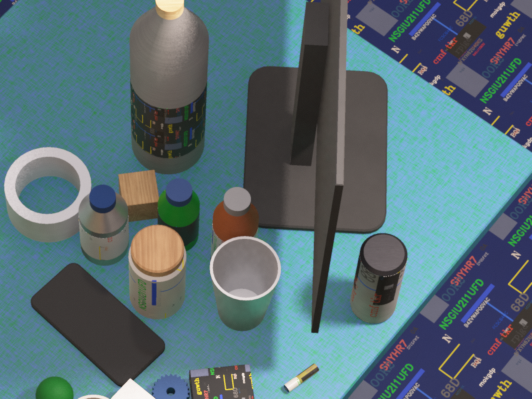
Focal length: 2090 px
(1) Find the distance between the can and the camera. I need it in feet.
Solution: 7.5
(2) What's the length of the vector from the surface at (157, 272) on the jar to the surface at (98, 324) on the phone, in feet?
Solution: 0.4
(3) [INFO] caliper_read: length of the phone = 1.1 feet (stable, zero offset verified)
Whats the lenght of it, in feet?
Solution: 1.1
